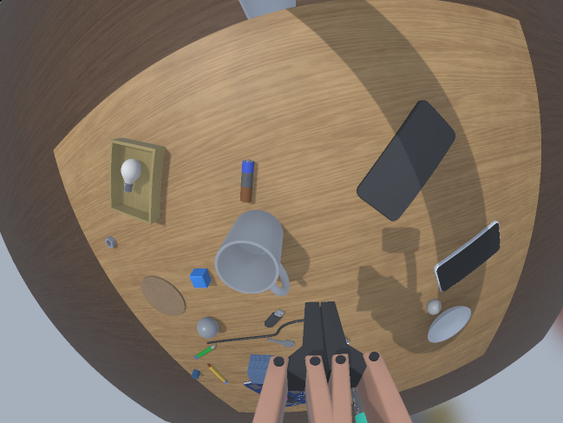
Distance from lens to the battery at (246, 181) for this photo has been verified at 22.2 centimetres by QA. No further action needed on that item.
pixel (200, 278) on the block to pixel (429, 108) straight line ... 33.2 centimetres
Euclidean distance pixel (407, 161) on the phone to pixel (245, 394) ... 60.9 centimetres
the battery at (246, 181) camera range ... 22.2 centimetres
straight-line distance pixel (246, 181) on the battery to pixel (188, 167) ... 7.2 centimetres
